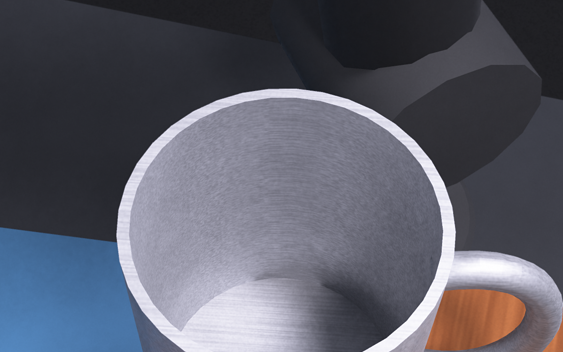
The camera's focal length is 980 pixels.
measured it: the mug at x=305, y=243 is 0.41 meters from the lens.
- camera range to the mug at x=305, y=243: 0.41 meters
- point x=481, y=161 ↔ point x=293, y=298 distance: 0.2 meters
